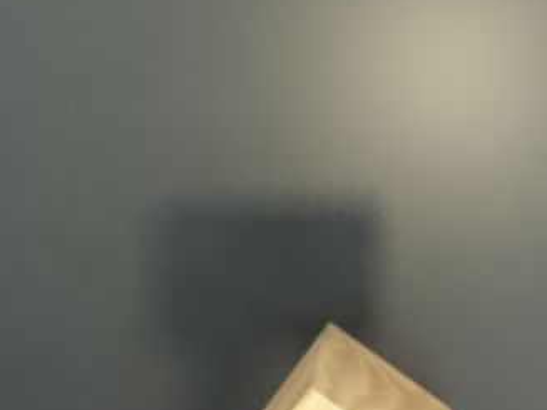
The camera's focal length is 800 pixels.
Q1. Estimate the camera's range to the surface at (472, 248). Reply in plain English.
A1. Seen from the camera, the surface at (472, 248) lies at a depth of 0.21 metres.

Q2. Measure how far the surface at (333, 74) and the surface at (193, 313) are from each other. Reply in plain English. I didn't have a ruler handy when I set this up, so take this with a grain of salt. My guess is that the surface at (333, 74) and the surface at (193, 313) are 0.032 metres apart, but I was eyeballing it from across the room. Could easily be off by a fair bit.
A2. From the surface at (333, 74) to the surface at (193, 313) it is 0.074 metres.

